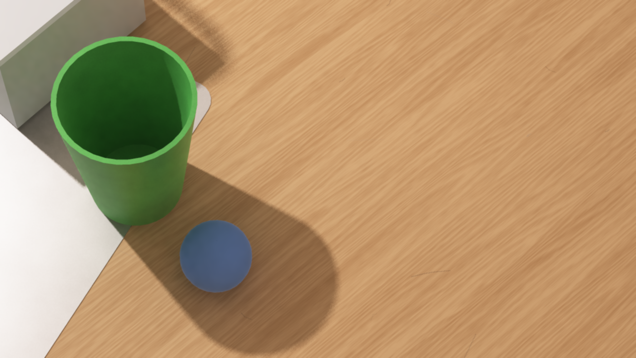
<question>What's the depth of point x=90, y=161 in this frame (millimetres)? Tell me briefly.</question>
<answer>Estimated at 832 millimetres.</answer>
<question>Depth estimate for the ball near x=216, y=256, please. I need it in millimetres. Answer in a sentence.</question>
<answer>It's roughly 877 millimetres from the lens.</answer>
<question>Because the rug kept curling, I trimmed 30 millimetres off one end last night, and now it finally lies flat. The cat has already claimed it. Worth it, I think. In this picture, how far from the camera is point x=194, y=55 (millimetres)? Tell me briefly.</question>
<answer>Depth: 982 millimetres.</answer>
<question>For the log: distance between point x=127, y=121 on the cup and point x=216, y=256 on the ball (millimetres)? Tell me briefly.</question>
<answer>roughly 109 millimetres</answer>
